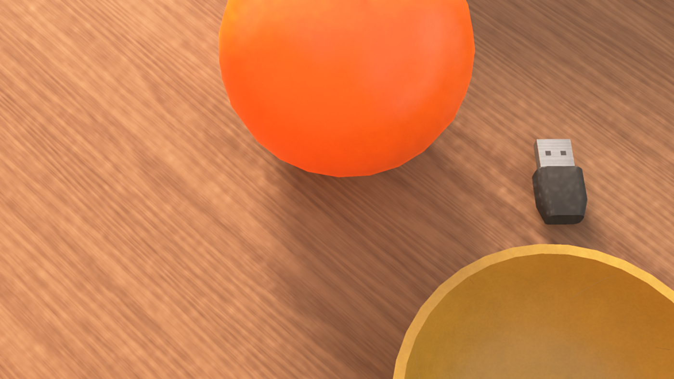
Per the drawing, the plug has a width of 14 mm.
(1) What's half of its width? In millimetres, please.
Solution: 7
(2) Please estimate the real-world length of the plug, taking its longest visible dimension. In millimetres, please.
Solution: 25
